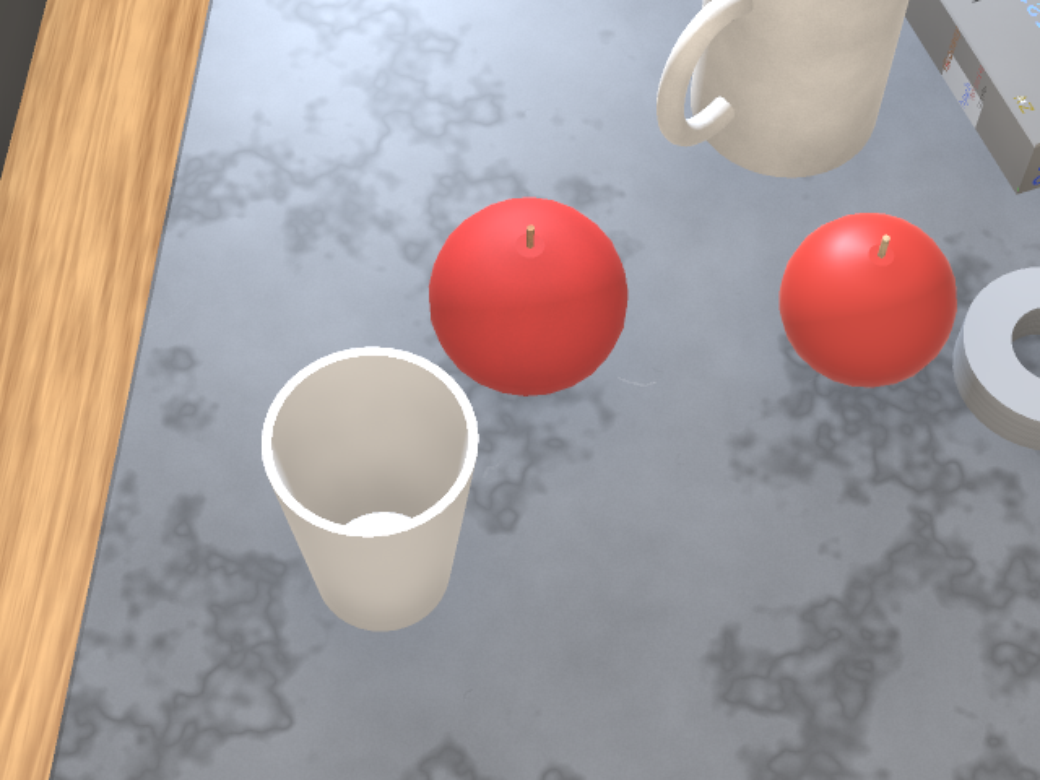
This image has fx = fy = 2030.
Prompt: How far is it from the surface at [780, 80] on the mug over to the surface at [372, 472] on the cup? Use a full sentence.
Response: A straight line from the surface at [780, 80] on the mug to the surface at [372, 472] on the cup would be 20.6 cm long.

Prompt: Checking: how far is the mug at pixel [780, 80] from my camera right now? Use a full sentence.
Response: In camera coordinates, the mug at pixel [780, 80] has a depth of 73 cm.

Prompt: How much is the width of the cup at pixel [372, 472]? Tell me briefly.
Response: The width of the cup at pixel [372, 472] is 6.2 cm.

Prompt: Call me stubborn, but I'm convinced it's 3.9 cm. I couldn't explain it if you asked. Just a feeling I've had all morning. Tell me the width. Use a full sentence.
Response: The width across the cup at pixel [372, 472] works out to 6.2 cm.

